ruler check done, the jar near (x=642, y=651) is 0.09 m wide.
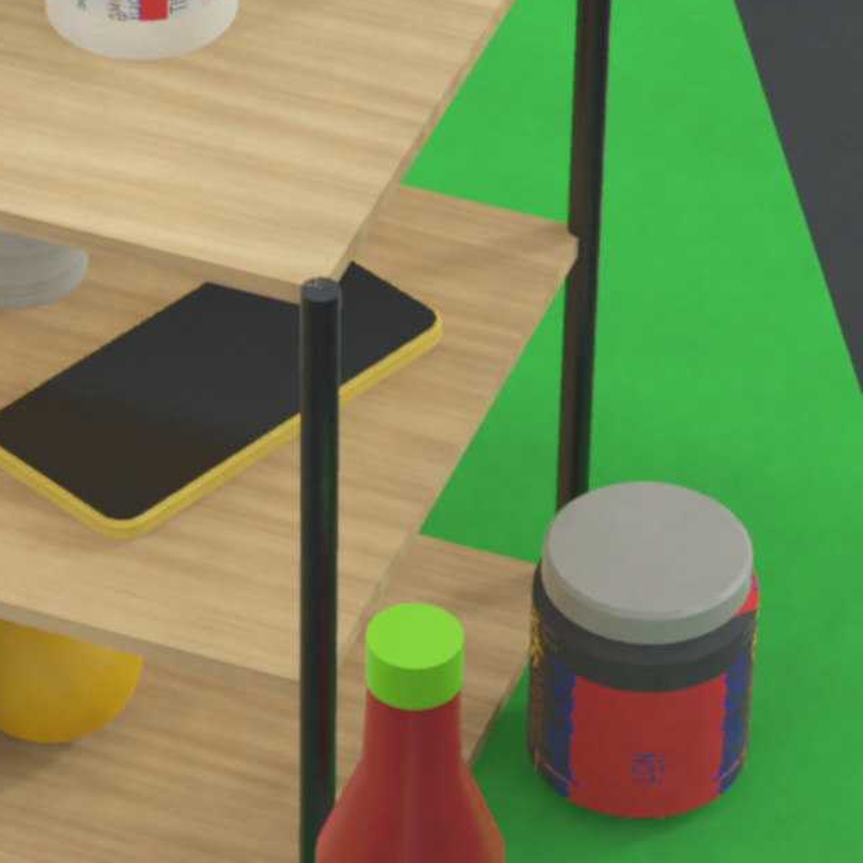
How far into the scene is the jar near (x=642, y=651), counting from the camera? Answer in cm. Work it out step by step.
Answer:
Actual size ≈ 9.0 cm, as given
Opposite edges: (531, 646), (753, 654)
Size in the image = √((753 - 531)² + (654 - 646)²) = 222 px
Focal length ≈ 5520 px
Distance = focal length × actual size / size in the image = 5520 × 9.0 / 222 = 223.8 cm
